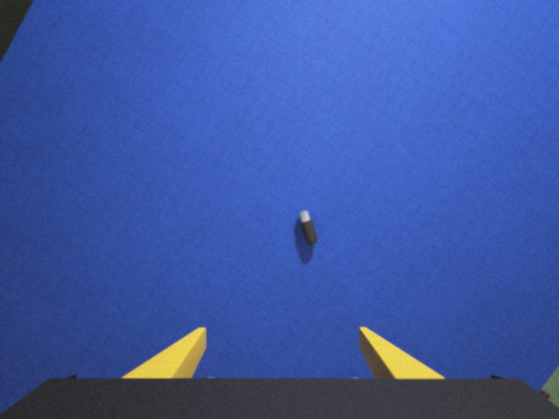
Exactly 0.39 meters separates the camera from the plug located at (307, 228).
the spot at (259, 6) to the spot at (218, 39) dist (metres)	0.072
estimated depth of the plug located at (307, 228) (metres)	0.39
